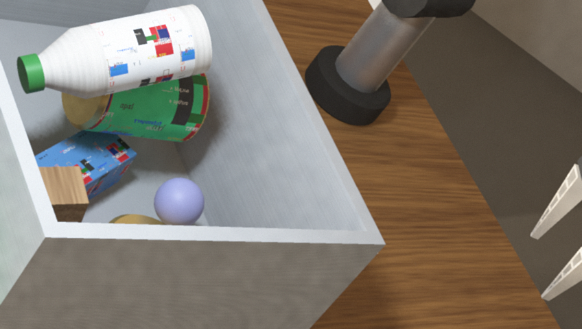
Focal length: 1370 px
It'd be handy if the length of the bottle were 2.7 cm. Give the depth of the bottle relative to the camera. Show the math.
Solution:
Actual size ≈ 15.5 cm
Edges: (18, 75), (209, 36)
Size in the image = √((209 - 18)² + (75 - 36)²) = 195 px
Depth = focal length · actual size / size in the image = 1370 · 15.5 / 195 = 108.9 cm
